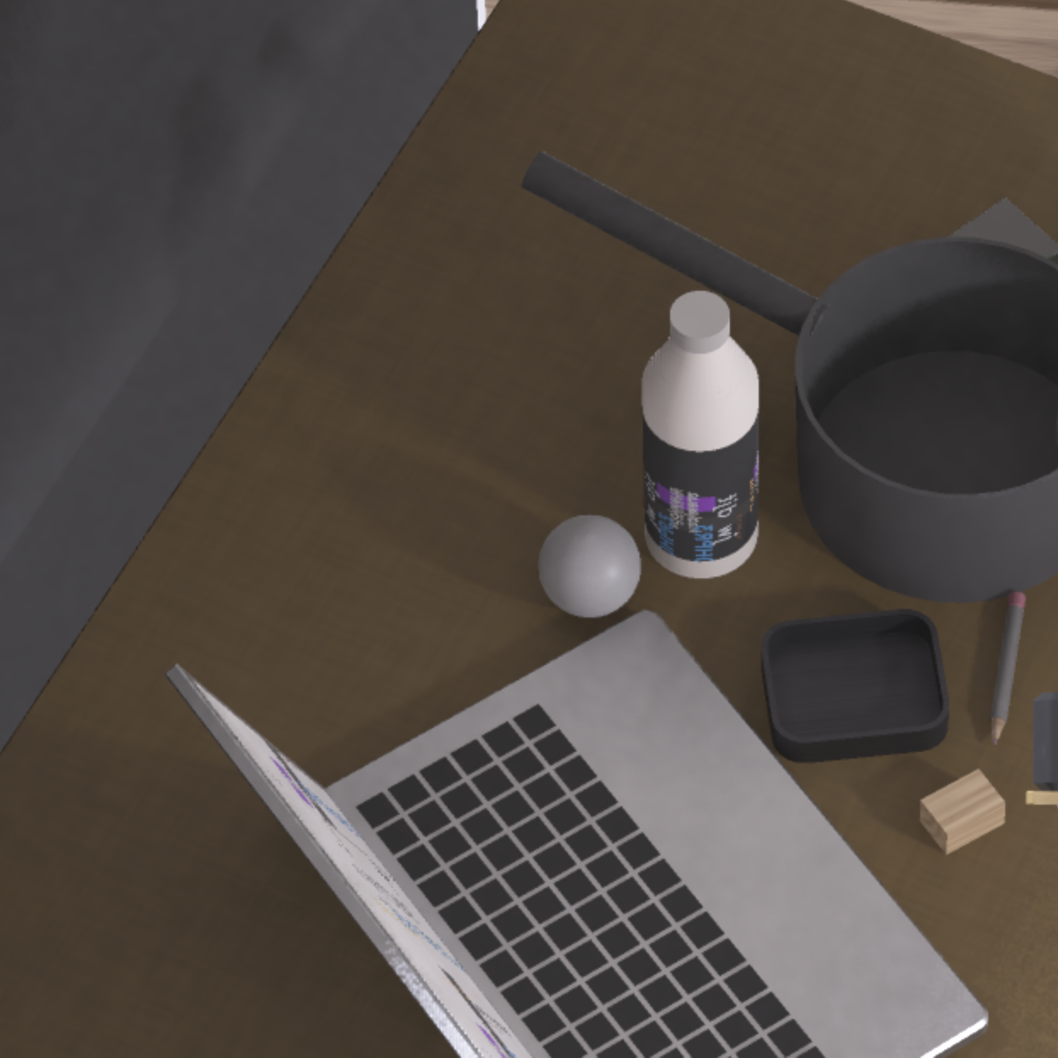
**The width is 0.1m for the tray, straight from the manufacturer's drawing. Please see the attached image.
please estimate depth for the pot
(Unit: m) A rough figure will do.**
Around 3.6m.

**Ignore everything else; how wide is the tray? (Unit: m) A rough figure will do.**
0.1m.

